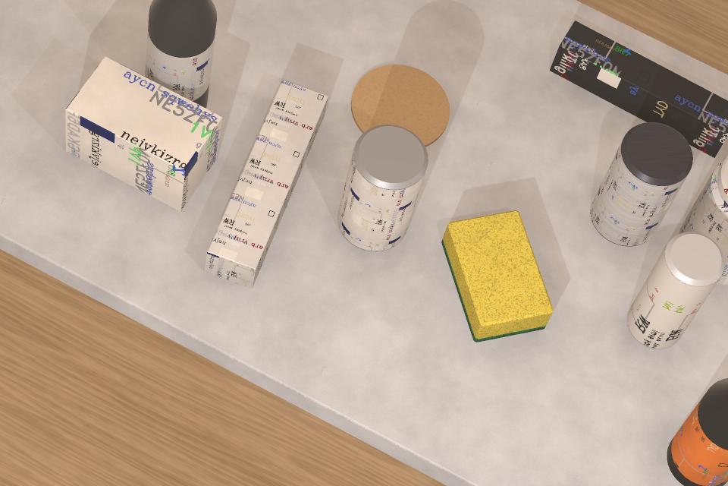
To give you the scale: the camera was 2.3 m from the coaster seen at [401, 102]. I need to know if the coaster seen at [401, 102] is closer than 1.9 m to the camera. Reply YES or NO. NO
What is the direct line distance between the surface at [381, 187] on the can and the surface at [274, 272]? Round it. 0.2 m
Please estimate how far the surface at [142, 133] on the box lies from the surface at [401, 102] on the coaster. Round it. 0.3 m
